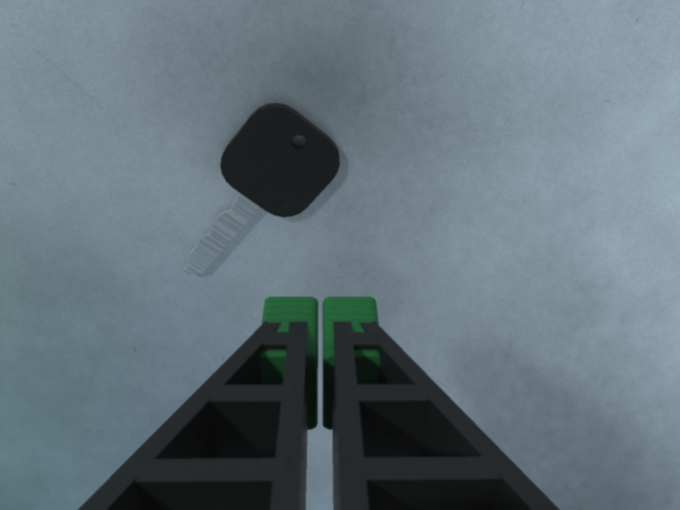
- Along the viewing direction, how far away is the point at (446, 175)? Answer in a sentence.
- Relative to the camera, the point at (446, 175) sits at a depth of 0.162 metres.
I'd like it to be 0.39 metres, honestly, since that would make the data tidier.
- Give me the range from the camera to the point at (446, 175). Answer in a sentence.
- The range from the camera to the point at (446, 175) is 0.162 metres.
